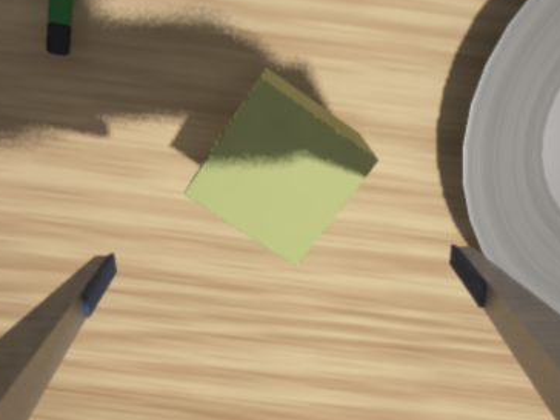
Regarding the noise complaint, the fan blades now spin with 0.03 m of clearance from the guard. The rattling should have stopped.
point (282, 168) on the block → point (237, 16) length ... 0.071 m.
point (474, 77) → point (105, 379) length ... 0.219 m.
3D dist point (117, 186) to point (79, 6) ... 0.074 m.
